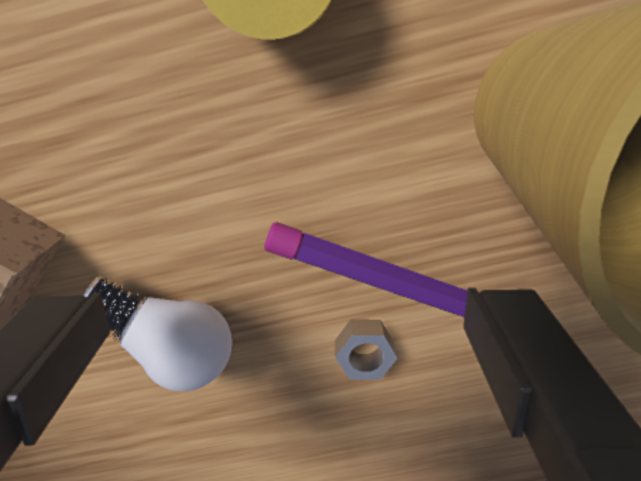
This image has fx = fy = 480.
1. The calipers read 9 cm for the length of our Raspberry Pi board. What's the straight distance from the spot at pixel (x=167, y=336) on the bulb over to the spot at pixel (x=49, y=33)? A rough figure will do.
Just about 10 cm.
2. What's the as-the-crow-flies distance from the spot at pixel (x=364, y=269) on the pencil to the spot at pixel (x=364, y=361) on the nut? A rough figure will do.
approx 4 cm
